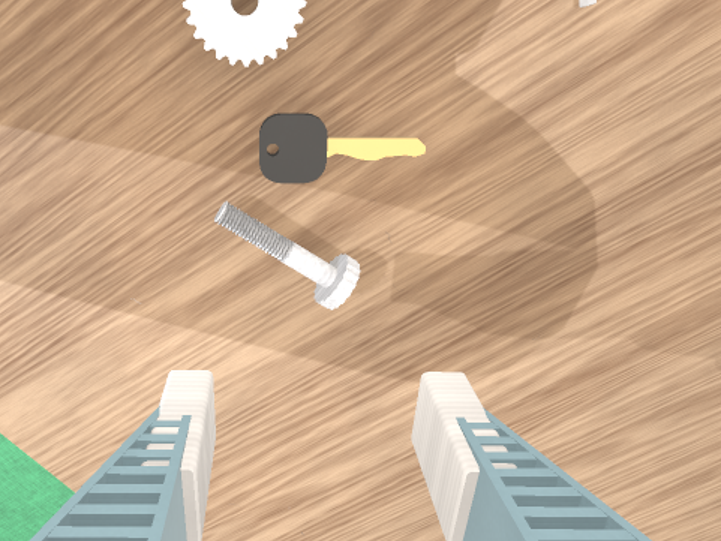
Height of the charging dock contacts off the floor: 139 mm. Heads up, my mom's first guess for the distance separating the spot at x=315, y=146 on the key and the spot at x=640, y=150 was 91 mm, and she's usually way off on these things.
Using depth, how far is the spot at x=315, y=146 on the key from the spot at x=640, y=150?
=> 109 mm.
